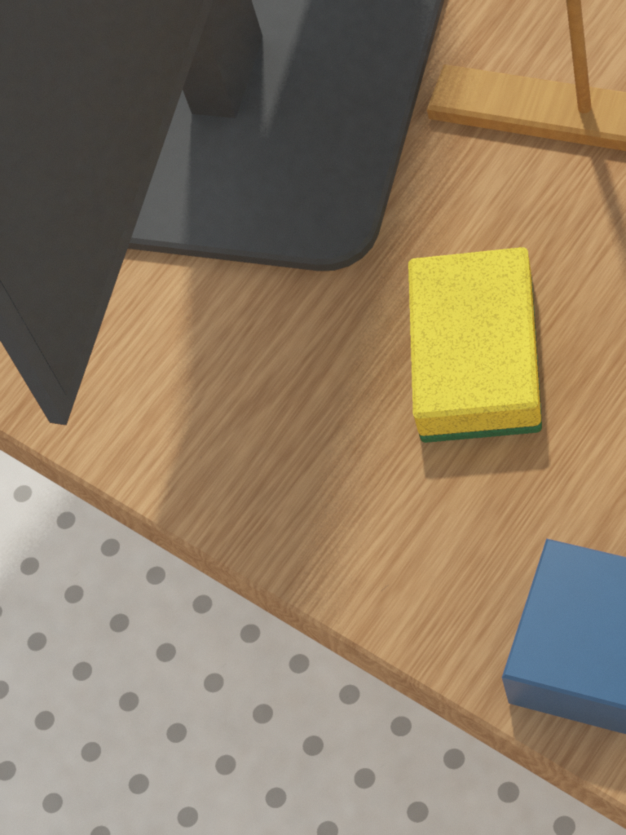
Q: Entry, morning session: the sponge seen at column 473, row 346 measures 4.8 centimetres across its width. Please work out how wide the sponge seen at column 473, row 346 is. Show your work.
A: Physical size ≈ 4.8 cm (as stated)
So the width is 4.8 cm.
